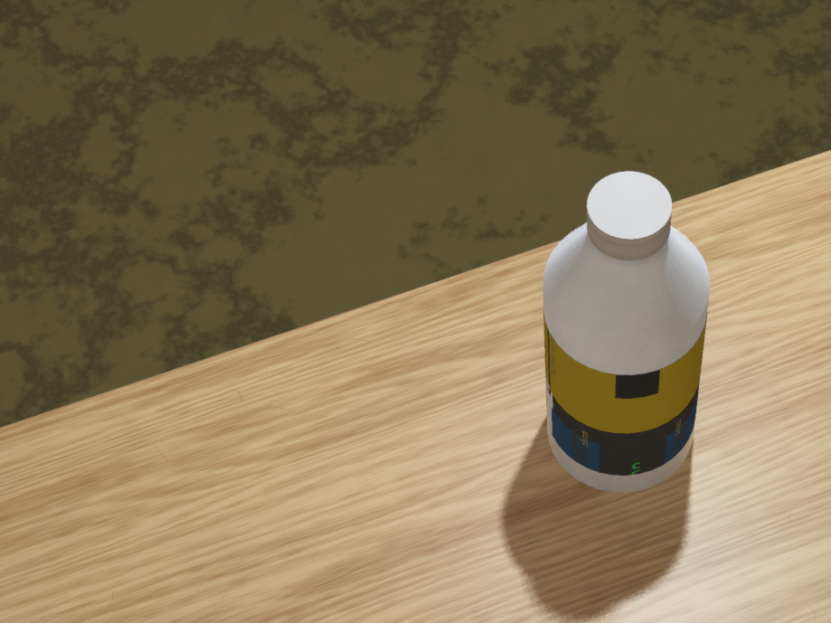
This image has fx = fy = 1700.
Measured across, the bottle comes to 6 cm.
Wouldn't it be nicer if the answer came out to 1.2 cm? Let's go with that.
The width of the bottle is 6 cm.
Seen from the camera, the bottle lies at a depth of 62.1 cm.
